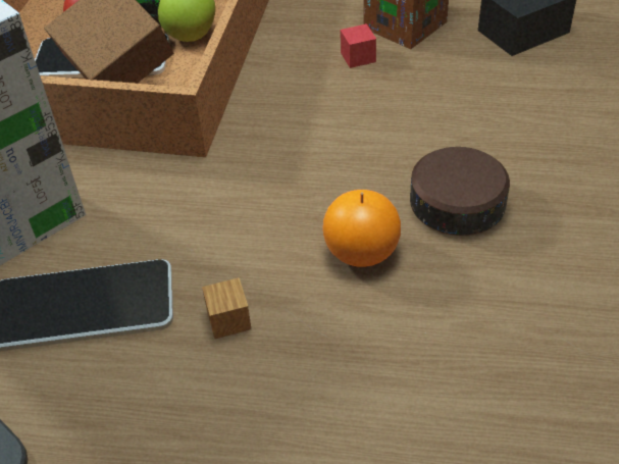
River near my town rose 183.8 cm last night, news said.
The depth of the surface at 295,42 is 94.7 cm.
